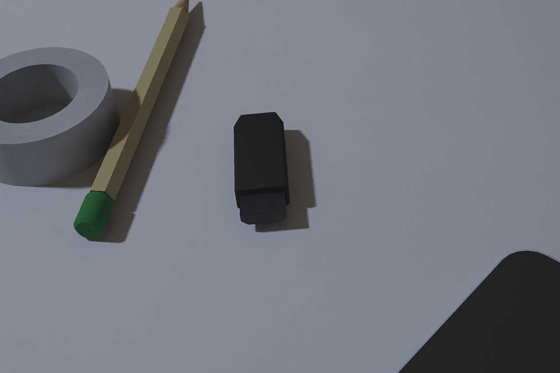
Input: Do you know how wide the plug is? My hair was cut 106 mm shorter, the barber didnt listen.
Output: about 17 mm
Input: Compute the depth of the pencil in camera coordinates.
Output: about 299 mm
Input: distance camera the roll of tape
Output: about 284 mm
